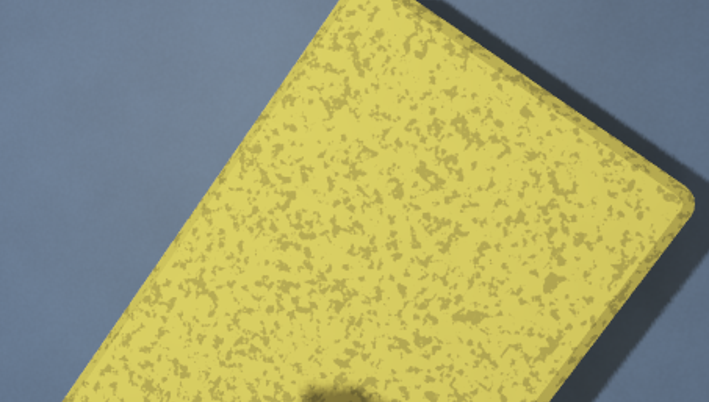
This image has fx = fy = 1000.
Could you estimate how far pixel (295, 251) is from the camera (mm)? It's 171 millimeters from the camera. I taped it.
171 millimeters

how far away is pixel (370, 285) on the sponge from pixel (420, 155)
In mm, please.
23 millimeters

